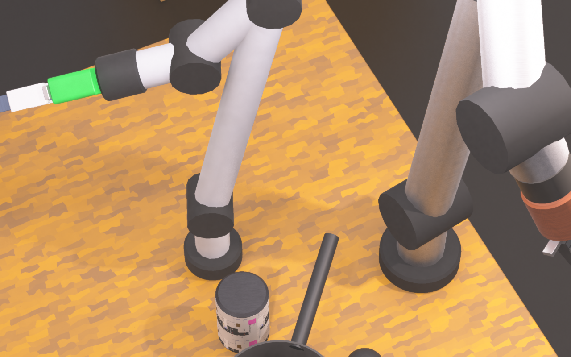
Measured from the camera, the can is 2.29 metres away.
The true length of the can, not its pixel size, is 0.11 metres.
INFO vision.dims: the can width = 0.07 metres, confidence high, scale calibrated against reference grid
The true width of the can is 0.07 metres.
